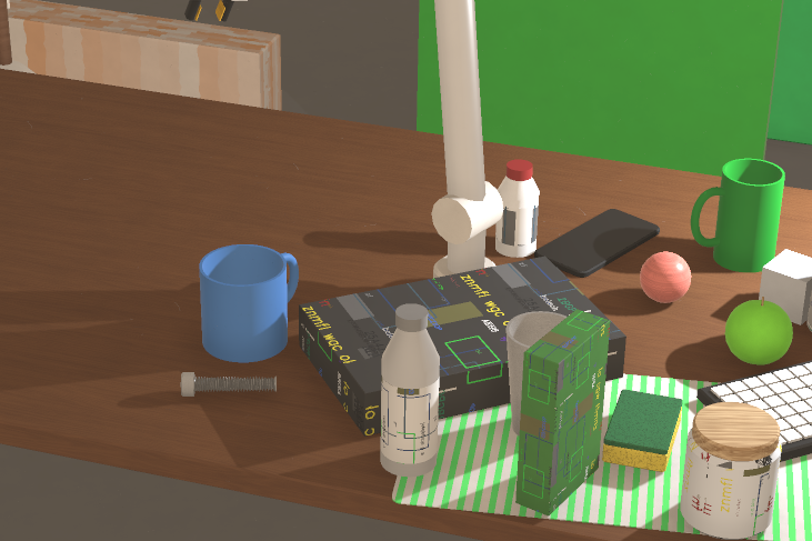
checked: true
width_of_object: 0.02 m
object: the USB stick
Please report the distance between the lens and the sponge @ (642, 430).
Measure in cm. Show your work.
True size ≈ 6.5 cm
Edge pixels: (609, 424), (675, 436)
Apparent size = √((675 - 609)² + (436 - 424)²) = 67 px
Focal length ≈ 1880 px
Depth = focal length · true size / apparent size = 1880 · 6.5 / 67 = 182.4 cm
